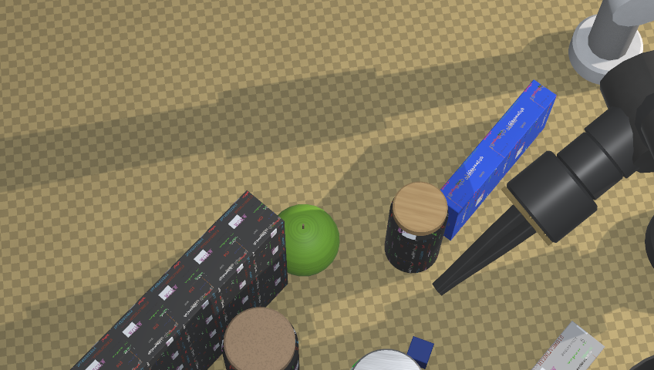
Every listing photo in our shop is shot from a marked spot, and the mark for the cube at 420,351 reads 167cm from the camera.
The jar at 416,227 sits 160cm from the camera.
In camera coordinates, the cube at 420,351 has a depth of 167cm.
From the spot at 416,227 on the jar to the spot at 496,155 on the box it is 18cm.
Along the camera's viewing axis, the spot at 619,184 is 180cm out.
